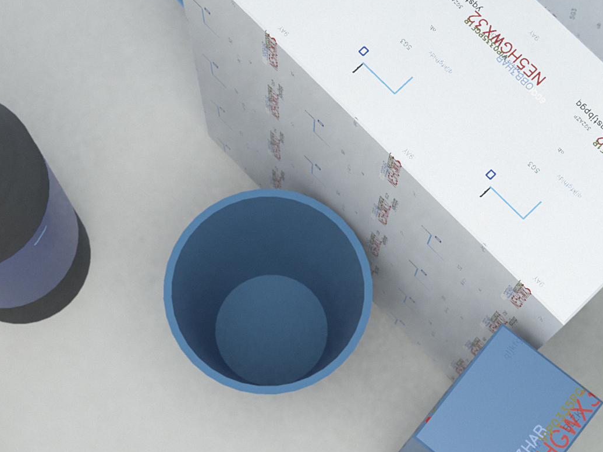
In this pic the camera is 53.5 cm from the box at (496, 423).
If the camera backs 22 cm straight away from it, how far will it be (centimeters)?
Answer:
75.5 cm
